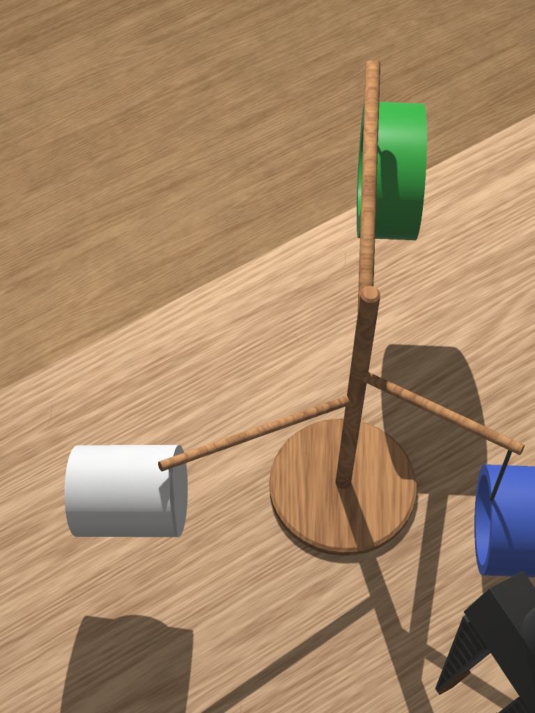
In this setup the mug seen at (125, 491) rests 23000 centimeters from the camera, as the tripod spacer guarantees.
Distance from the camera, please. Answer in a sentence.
I think there's been a mix-up: it looks like 99.3 centimeters, not 23000 centimeters.
